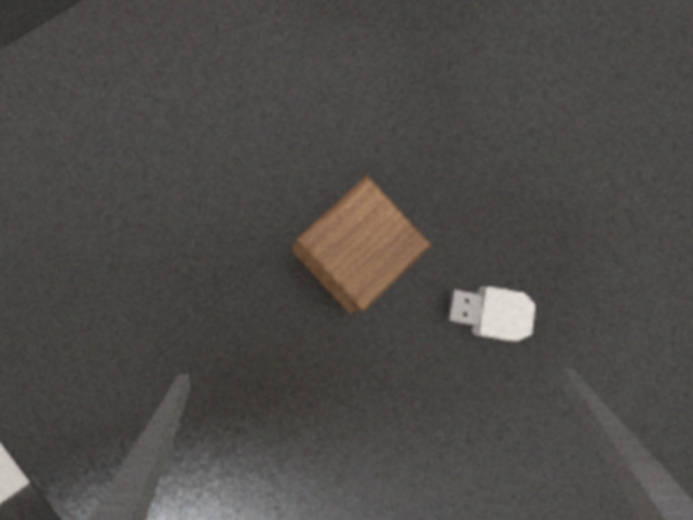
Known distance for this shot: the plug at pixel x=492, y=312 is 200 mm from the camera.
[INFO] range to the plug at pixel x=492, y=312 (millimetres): 200
